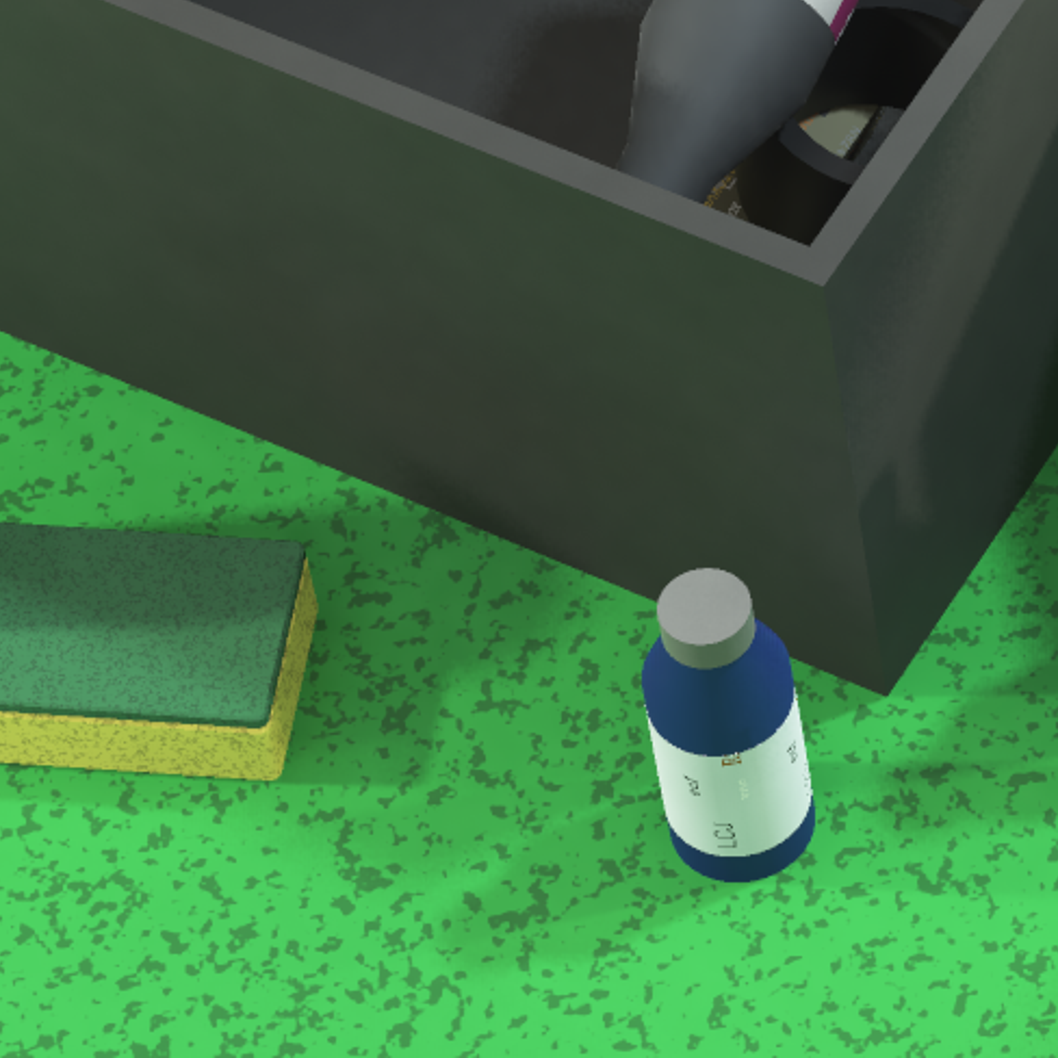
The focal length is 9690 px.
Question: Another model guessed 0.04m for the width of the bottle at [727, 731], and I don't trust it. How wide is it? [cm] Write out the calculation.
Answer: Depth ~ 309.6 cm
Edges: (651, 738), (798, 711)
Apparent span = sqrt((798 - 651)**2 + (738 - 711)**2) = 149 px
True span = depth * apparent span / focal length = 309.6 * 149 / 9690 = 4.8 cm
